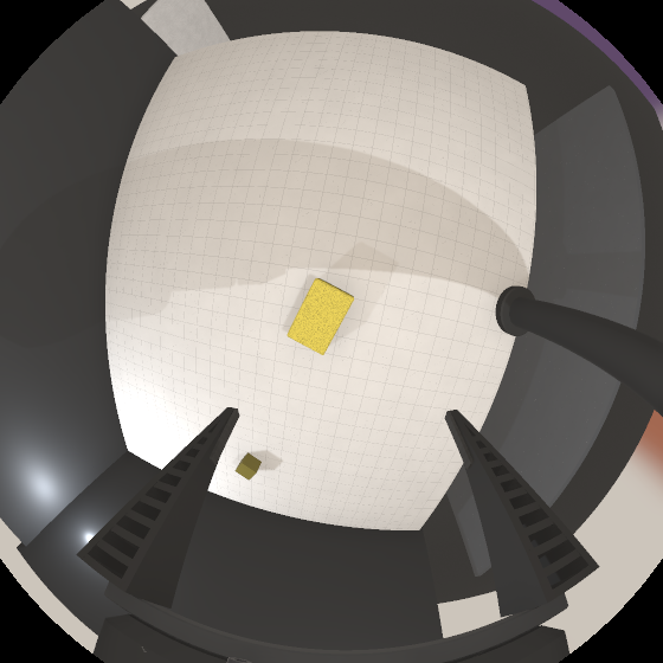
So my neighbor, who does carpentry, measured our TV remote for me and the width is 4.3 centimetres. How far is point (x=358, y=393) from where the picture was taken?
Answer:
42.6 centimetres
